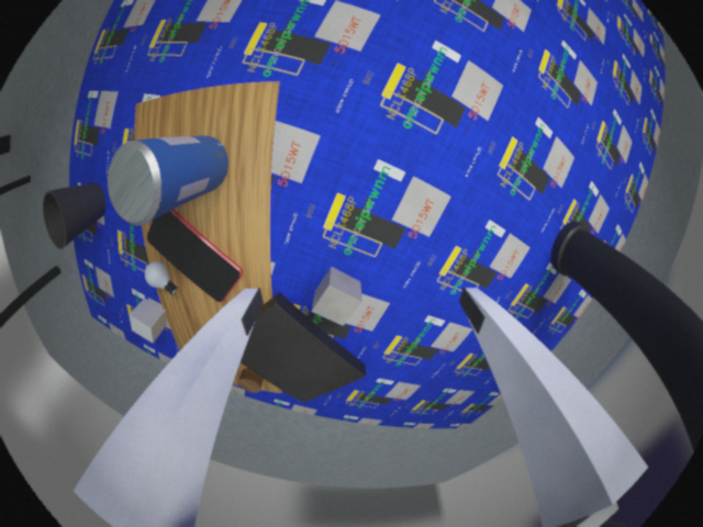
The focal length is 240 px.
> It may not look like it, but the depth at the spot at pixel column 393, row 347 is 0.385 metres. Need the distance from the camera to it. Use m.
0.385 metres
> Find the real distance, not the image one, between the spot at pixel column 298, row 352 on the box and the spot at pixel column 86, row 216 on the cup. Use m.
0.408 metres
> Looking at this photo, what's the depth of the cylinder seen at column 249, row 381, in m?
0.386 metres
